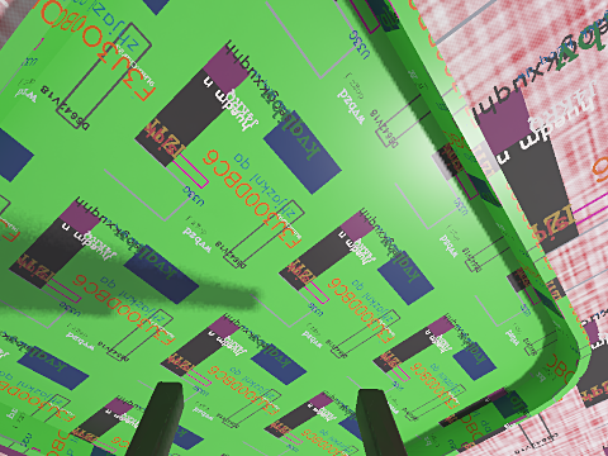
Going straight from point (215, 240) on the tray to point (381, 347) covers 11.5 cm.
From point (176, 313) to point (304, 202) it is 8.5 cm.
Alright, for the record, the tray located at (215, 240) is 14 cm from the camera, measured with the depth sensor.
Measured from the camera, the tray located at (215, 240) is 14 cm away.
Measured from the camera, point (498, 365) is 21.1 cm away.
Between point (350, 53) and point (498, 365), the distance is 20.2 cm.
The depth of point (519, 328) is 19.8 cm.
